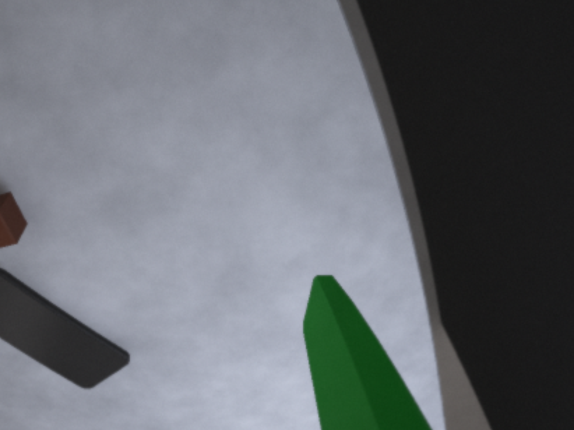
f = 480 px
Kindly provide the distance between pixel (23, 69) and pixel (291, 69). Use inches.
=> 6.4
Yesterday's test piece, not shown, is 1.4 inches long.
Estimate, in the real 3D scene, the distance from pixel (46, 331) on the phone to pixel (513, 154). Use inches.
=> 25.9
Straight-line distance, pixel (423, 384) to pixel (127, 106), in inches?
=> 15.6
